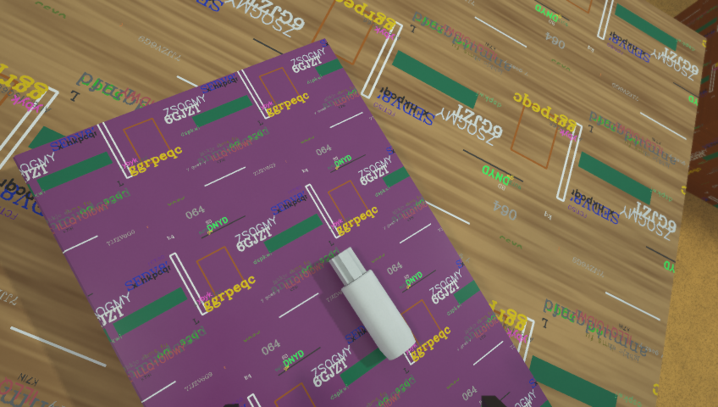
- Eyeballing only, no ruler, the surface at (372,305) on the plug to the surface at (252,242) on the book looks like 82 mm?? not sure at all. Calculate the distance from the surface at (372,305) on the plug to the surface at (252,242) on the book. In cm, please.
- Straight line: 6.7 centimeters.
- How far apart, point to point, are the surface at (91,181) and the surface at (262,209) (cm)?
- I get 8 centimeters.
